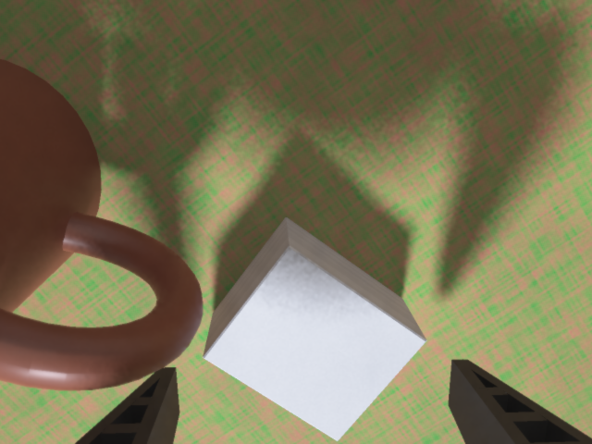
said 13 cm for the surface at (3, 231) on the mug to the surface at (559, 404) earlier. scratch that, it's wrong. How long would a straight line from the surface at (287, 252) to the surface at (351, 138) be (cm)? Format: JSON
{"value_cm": 4.1}
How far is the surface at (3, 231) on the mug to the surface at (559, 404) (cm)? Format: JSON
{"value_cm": 17.3}
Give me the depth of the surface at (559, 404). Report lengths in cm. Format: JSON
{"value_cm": 17.9}
